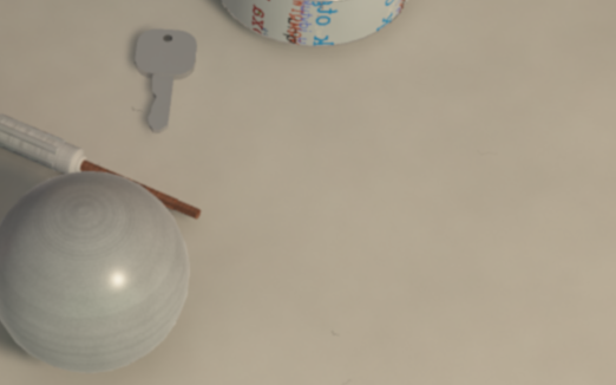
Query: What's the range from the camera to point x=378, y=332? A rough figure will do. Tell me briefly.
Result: 55 centimeters, roughly.
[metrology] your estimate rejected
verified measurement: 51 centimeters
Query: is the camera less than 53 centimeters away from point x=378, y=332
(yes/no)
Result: Yes.
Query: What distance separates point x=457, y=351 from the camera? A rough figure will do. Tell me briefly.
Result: 51 centimeters from the camera.
